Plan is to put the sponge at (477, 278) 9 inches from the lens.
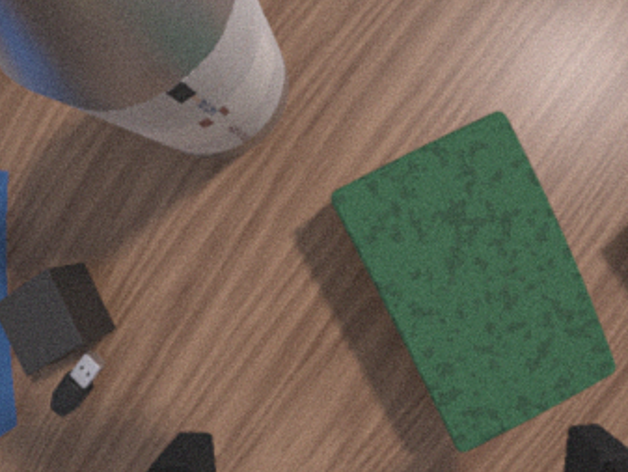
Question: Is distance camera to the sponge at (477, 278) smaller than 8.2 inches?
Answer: Yes.

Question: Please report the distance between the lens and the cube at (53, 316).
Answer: 7 inches.

